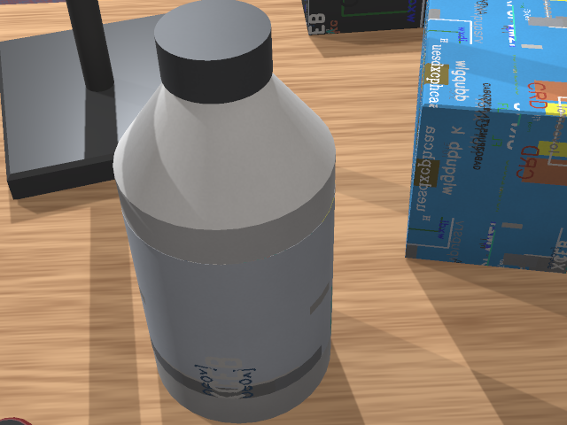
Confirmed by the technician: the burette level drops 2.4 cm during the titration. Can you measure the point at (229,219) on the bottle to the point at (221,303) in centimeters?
about 3.2 cm
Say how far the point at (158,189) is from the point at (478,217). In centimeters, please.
about 14.2 cm
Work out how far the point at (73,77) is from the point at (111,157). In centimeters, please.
about 6.8 cm
